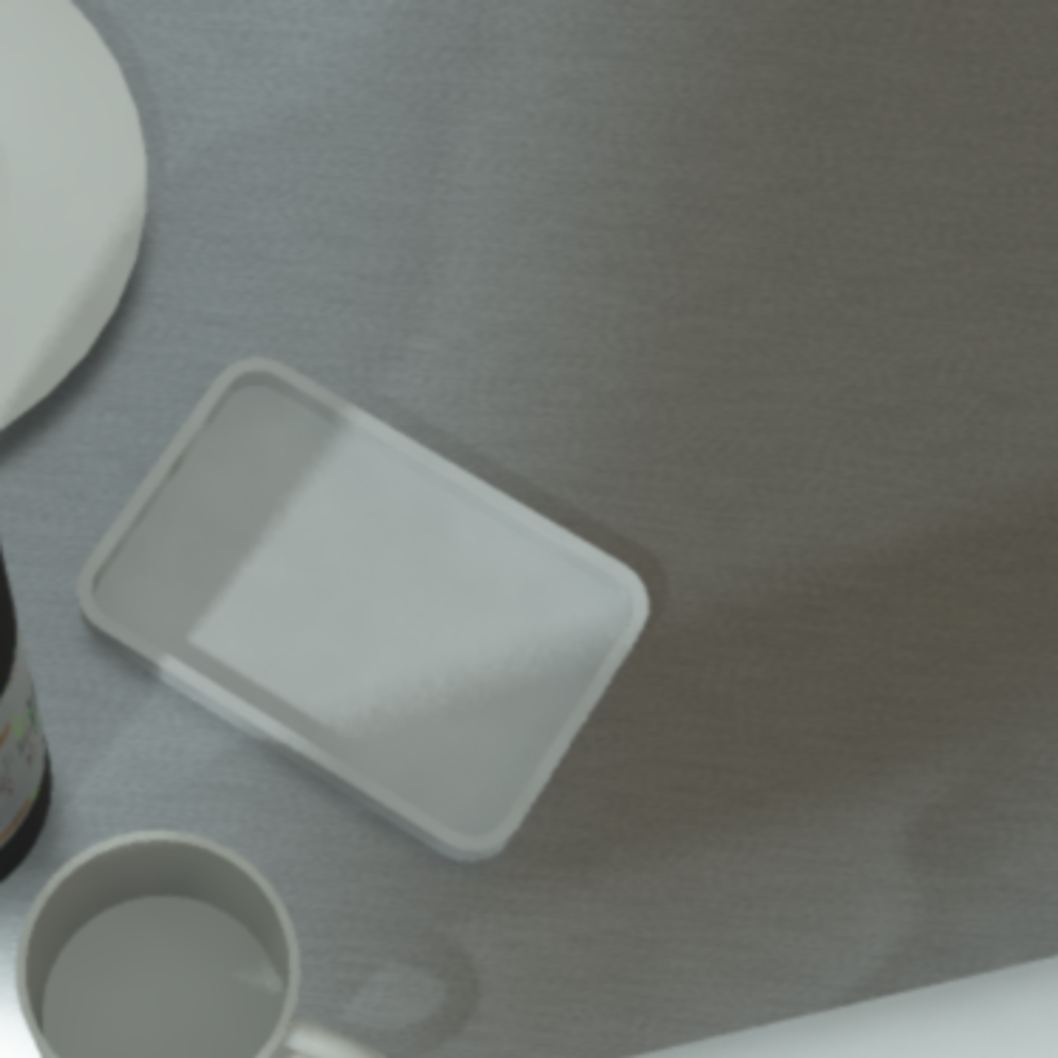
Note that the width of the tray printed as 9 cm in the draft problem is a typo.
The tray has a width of 12 cm.
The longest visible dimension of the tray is 17 cm.
